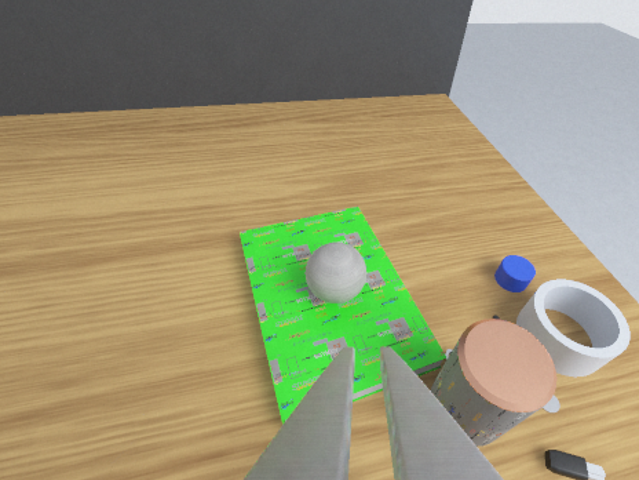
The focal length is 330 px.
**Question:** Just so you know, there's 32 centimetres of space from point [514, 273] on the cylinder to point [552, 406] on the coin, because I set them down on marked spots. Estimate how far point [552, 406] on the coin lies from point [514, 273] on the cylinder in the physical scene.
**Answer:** 32 centimetres

